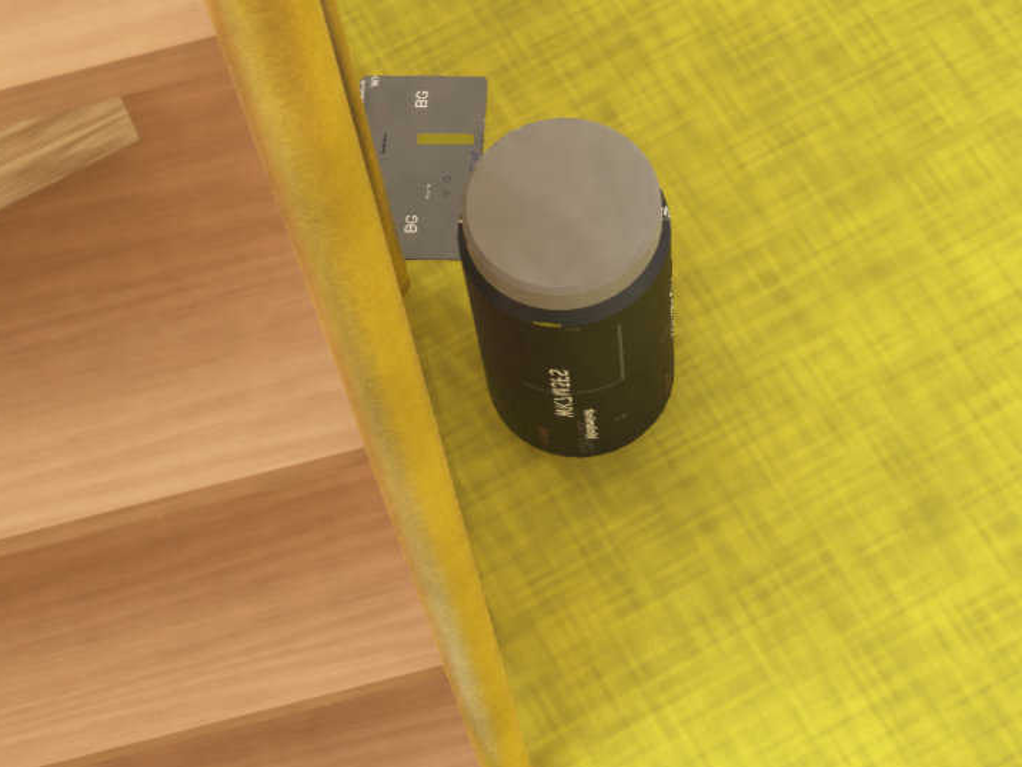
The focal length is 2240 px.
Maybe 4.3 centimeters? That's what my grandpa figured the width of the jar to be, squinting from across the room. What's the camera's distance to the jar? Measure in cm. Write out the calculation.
Actual span ≈ 7.1 cm
Edge pixels: (467, 290), (671, 285)
Span in pixels = sqrt((671 - 467)^2 + (290 - 285)^2) = 204 px
Depth = focal length * actual span / span in pixels = 2240 * 7.1 / 204 = 78.0 cm
